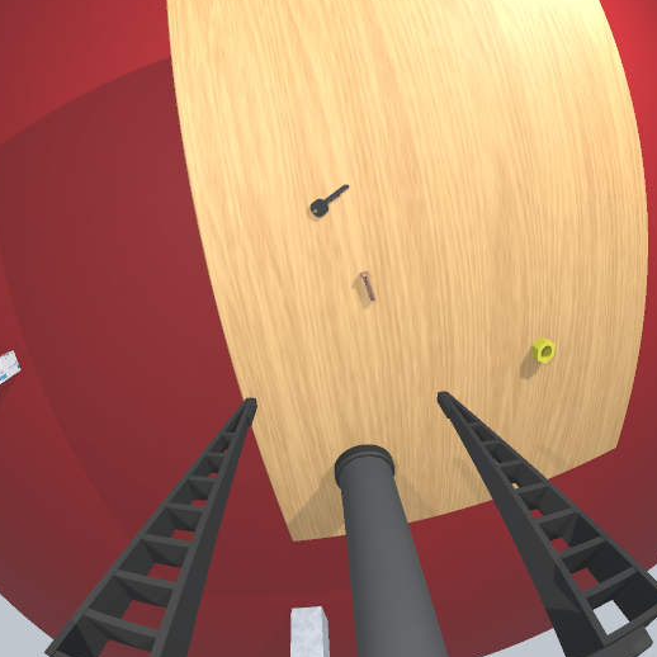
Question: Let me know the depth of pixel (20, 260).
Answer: ~92.7 cm

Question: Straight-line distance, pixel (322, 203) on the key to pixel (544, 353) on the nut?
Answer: ~38.1 cm

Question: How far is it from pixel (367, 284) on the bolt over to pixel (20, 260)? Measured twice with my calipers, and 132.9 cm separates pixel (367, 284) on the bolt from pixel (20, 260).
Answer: 132.9 cm

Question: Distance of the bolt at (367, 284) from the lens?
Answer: ~40.1 cm

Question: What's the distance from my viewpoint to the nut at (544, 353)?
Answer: ~44.8 cm

